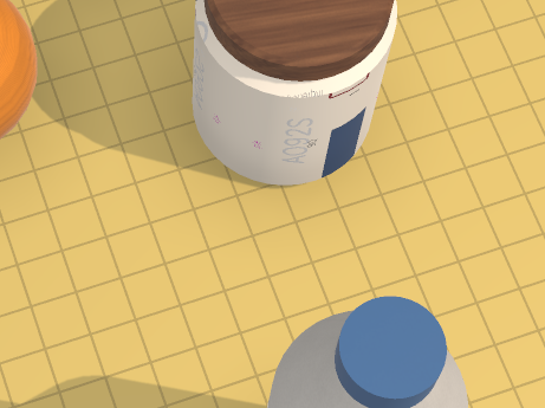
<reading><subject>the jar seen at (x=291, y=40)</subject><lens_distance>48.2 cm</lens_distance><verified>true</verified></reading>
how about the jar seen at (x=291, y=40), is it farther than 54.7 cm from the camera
No.
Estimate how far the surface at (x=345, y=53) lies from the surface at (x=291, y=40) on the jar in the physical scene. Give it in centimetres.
1.7 cm.
